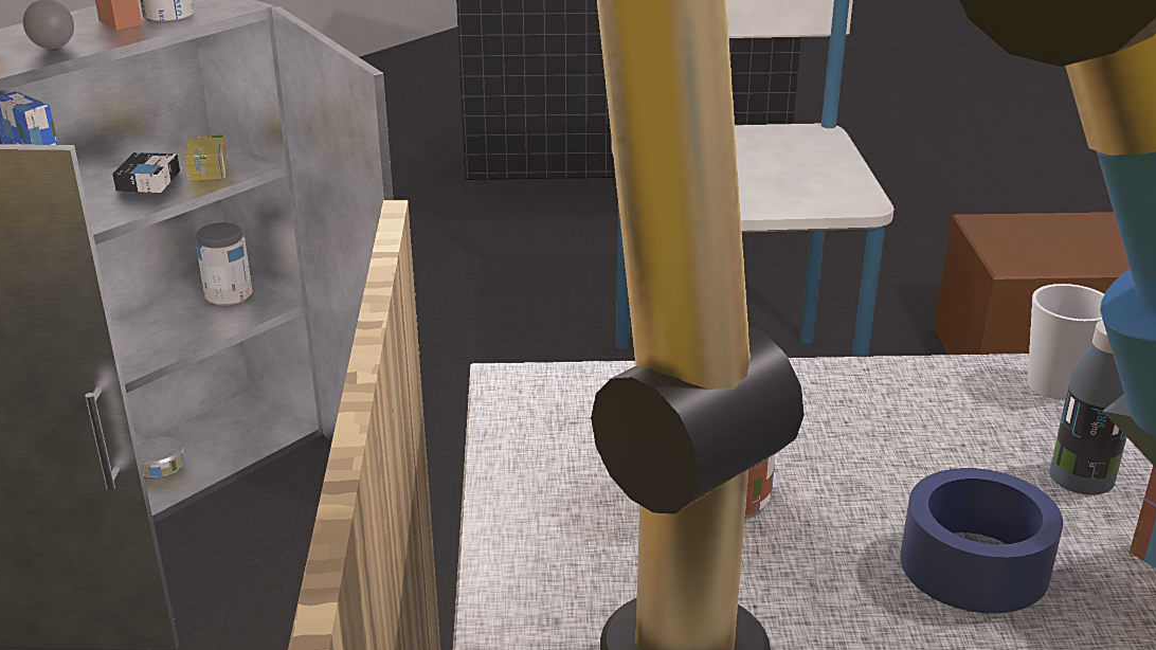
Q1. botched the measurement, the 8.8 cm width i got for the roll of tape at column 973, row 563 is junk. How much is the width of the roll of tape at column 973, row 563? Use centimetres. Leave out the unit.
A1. 9.8

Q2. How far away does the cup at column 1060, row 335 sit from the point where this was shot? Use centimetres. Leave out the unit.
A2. 110.2

